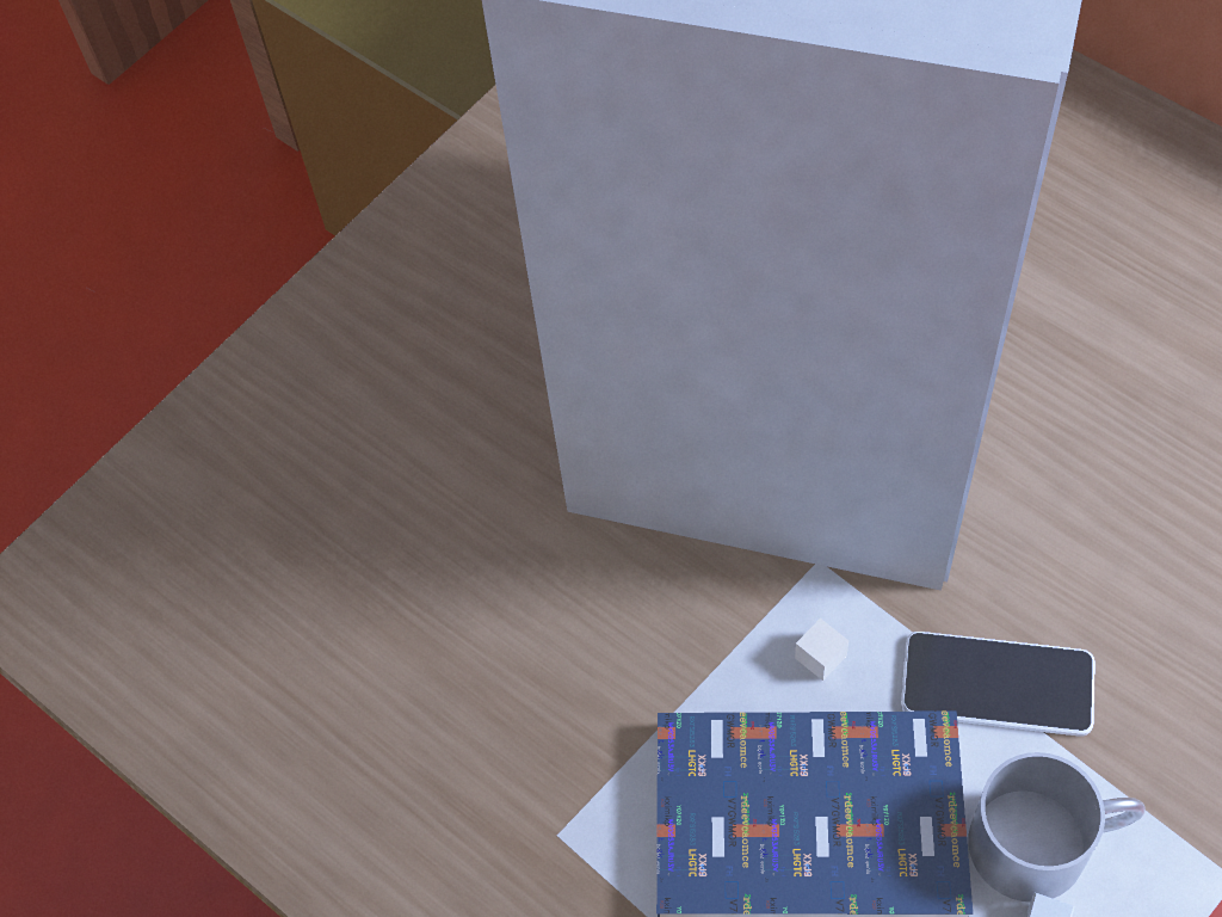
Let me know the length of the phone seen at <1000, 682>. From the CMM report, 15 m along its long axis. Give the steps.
15 m can't be right, so I'll go by the picture.
Depth ≈ 141.1 cm
Opposite edges: (903, 673), (1093, 694)
Size in pixels = √((1093 - 903)² + (694 - 673)²) = 191 px
Focal length ≈ 1820 px
Actual size = depth · size in pixels / focal length = 141.1 · 191 / 1820 = 14.8 cm
